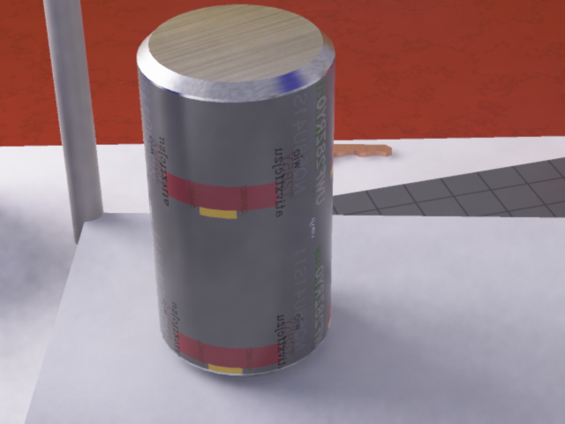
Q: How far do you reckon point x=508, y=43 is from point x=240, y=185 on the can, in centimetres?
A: 194 cm
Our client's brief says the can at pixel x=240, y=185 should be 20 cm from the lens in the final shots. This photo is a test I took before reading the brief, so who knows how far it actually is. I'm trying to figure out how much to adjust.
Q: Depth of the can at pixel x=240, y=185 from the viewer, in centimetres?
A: 39 cm
